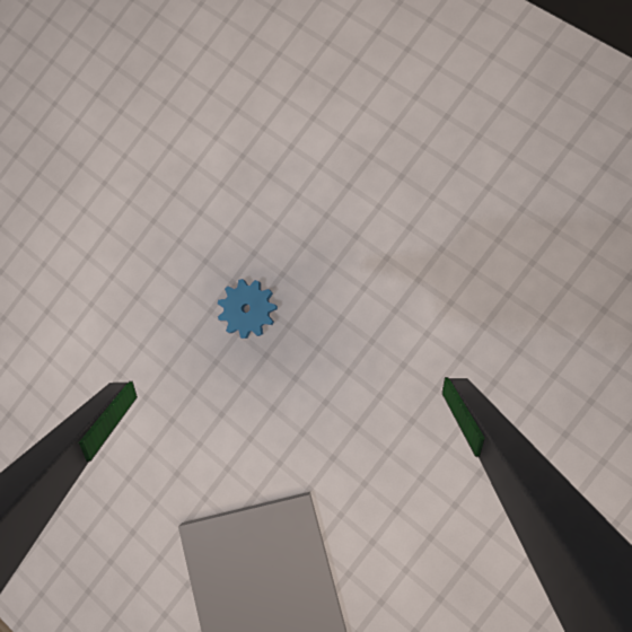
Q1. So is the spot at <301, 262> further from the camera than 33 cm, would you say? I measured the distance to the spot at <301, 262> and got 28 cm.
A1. no

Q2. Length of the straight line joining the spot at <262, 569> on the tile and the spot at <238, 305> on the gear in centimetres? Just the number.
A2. 20.2

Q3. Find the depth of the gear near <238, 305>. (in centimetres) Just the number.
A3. 27.5

